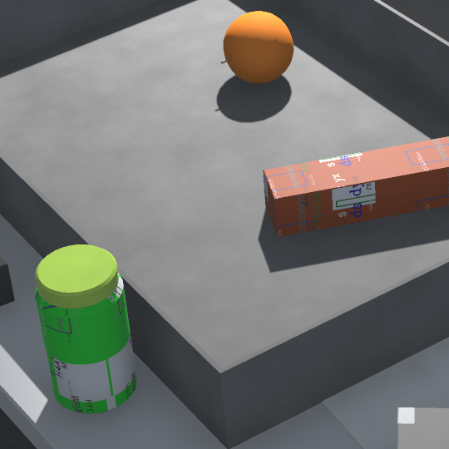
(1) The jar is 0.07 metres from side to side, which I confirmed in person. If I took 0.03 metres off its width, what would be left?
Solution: Going by the figure you gave, it's 0.04 metres.
